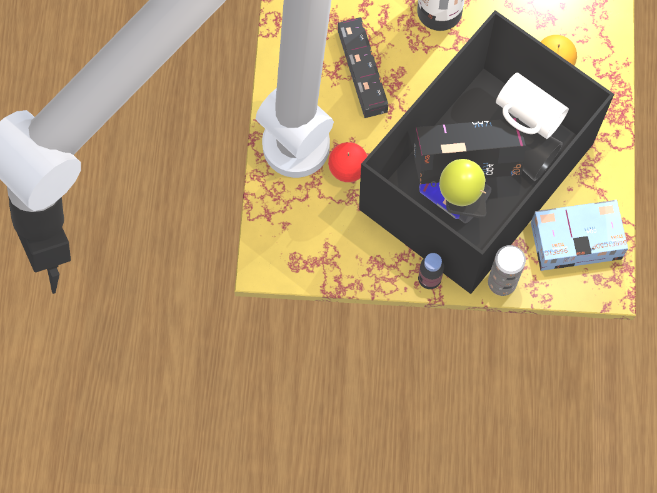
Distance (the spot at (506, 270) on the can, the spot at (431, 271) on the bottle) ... 0.14 m.
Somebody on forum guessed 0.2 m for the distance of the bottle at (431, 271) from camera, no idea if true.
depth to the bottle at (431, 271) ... 2.56 m.
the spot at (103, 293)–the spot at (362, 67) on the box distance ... 1.11 m.
